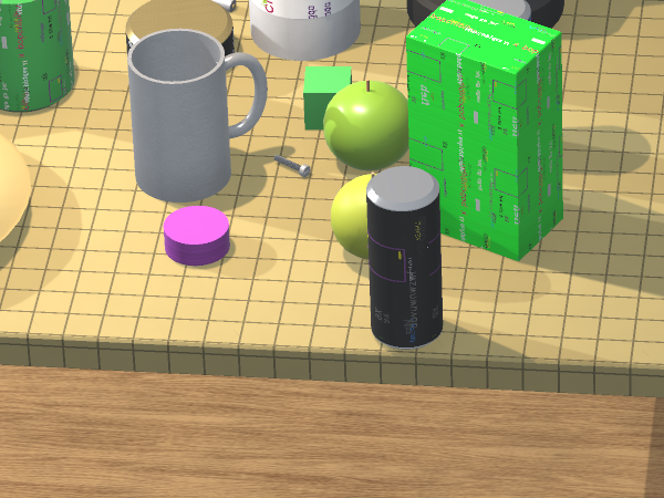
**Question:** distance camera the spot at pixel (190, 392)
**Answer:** 16 ft

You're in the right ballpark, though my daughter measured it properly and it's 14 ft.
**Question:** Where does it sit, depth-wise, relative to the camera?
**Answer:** 14 ft

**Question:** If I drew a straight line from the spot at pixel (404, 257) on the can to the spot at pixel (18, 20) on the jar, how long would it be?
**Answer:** 1.2 ft

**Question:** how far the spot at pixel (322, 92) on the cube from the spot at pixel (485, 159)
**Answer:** 0.6 ft

